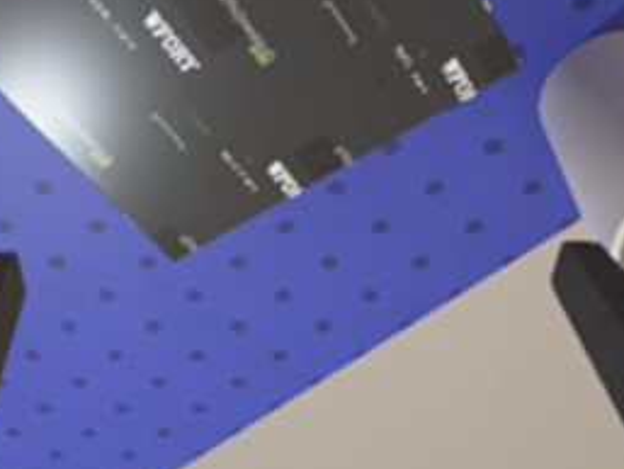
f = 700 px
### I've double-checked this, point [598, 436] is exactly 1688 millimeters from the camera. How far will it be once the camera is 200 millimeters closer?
1488 millimeters

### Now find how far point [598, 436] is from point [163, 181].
1690 millimeters

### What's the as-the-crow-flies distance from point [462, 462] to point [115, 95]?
1678 millimeters

